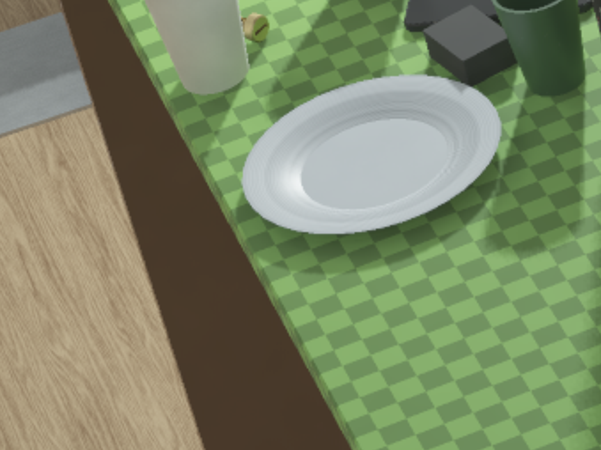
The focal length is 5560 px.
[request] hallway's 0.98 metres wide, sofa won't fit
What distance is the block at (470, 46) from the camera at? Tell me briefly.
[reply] Roughly 4.41 metres.
